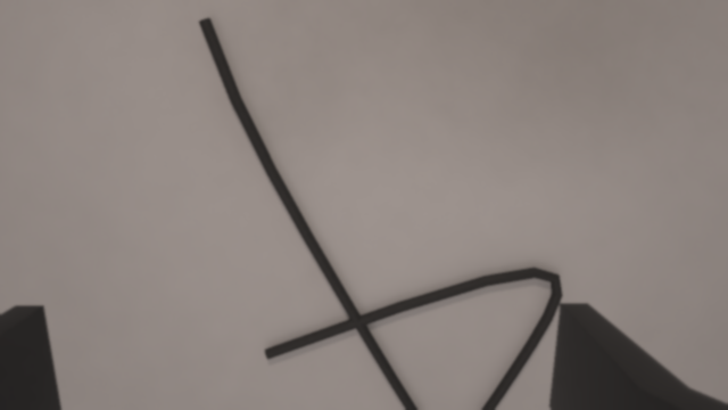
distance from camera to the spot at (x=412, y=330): 21 centimetres
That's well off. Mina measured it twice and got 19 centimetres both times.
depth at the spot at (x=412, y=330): 19 centimetres
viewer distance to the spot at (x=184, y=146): 18 centimetres
